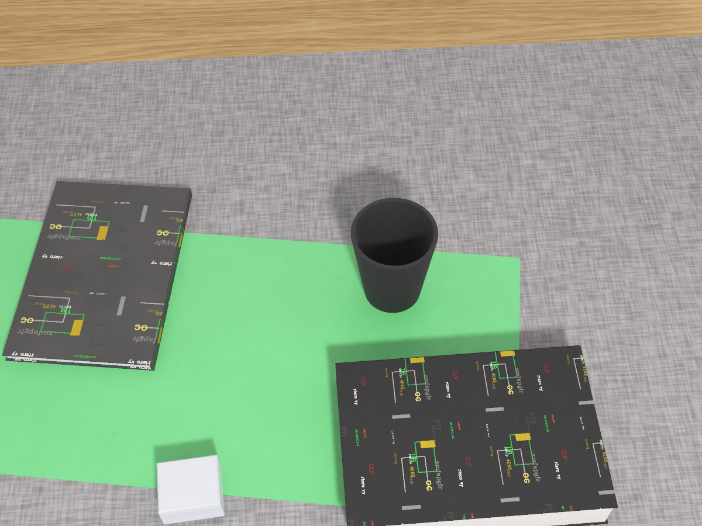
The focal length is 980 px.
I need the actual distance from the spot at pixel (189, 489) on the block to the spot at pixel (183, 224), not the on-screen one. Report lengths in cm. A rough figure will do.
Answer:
It's about 24 centimeters.
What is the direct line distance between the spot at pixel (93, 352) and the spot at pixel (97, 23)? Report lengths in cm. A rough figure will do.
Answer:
I get 167 centimeters.
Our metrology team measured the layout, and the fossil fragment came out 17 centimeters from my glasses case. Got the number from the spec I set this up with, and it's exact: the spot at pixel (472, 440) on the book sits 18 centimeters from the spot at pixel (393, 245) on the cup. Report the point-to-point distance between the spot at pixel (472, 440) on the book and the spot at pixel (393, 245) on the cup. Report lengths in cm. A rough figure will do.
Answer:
Straight line: 18 centimeters.
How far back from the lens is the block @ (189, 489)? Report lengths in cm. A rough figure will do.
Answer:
69 centimeters.
